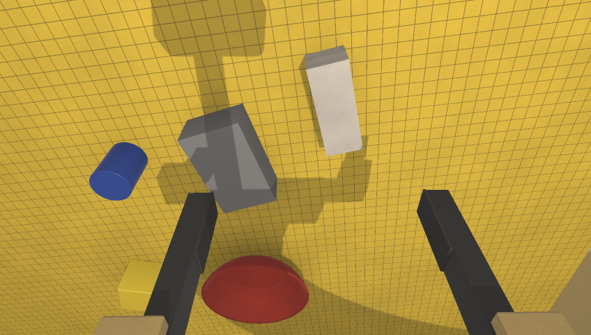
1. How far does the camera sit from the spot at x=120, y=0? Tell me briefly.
Its depth is about 22.1 centimeters.
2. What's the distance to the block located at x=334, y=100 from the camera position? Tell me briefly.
It's about 23.7 centimeters away.
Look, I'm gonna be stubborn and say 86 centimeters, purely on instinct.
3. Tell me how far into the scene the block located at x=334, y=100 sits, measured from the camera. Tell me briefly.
Depth: 23.7 centimeters.
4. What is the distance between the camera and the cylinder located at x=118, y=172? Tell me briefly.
26.3 centimeters from the camera.
